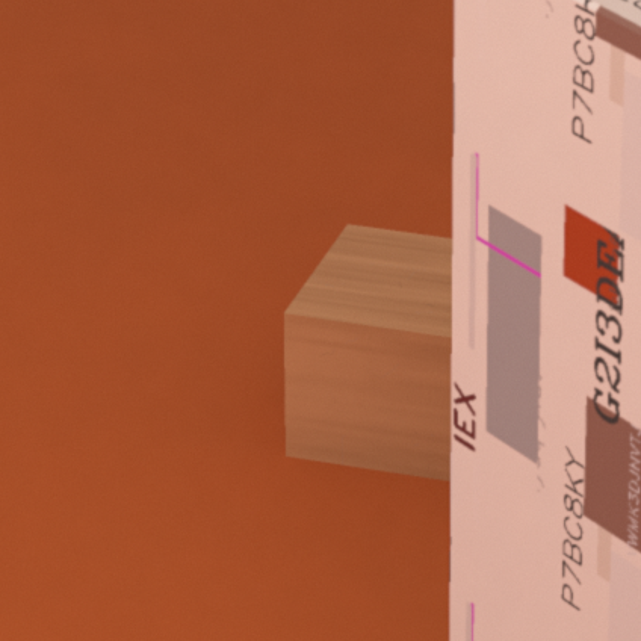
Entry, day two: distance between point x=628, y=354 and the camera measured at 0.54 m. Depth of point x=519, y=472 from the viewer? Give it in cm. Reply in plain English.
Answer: The camera is 56.8 cm from point x=519, y=472.
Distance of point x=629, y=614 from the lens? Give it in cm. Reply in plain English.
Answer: That's 55.6 cm.
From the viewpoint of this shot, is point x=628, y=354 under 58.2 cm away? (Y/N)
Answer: Y.
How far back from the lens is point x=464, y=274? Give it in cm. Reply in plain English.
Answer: It's 56.6 cm away.
